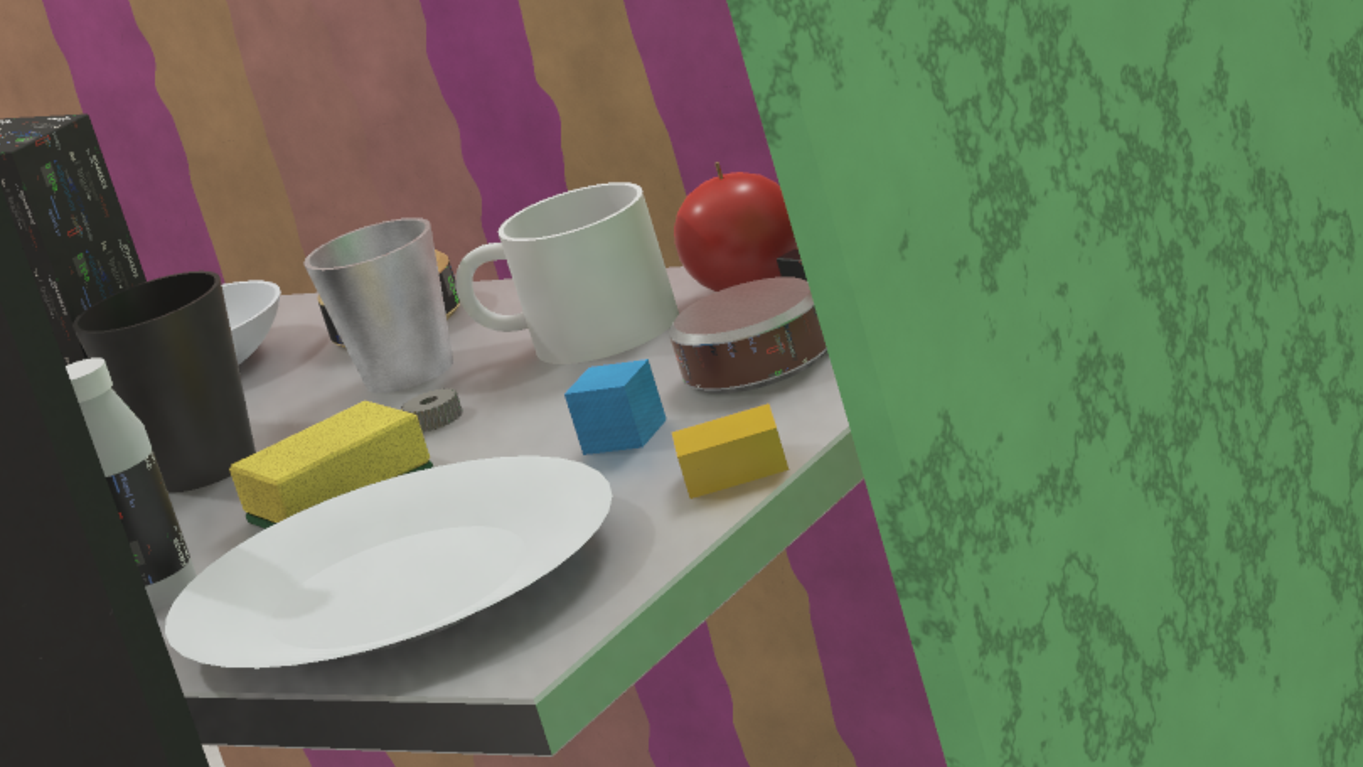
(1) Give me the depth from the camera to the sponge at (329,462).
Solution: 6.3 ft
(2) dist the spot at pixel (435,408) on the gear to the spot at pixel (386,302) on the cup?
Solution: 0.3 ft
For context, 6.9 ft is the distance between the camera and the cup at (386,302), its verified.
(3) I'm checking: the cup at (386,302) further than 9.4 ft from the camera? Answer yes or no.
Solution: No
